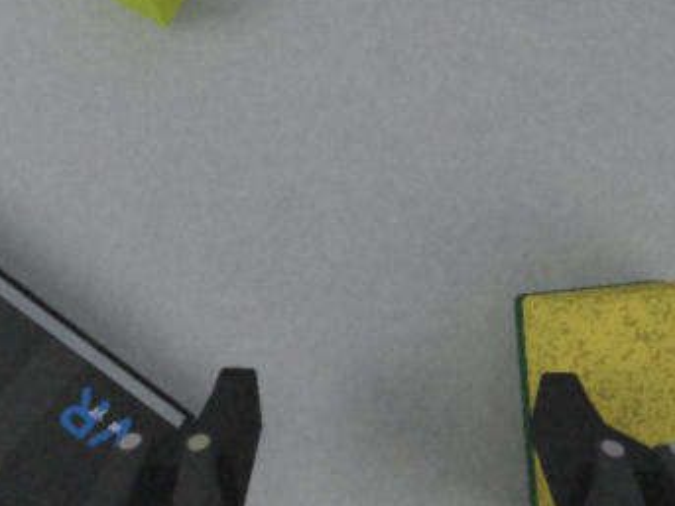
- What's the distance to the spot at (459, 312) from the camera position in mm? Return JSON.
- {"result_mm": 187}
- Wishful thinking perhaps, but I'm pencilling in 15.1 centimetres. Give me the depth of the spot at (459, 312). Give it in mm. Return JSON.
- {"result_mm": 187}
